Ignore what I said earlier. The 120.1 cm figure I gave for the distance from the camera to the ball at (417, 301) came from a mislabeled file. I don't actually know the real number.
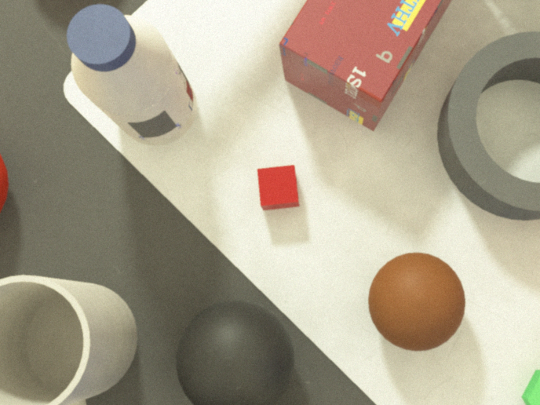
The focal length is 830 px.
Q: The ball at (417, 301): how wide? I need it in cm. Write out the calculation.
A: Distance from the camera: about 47.0 cm
Opposite edges: (371, 316), (462, 286)
Apparent span = sqrt((462 - 371)^2 + (316 - 286)^2) = 96 px
True span = distance from the camera * apparent span / focal length = 47.0 * 96 / 830 = 5.4 cm
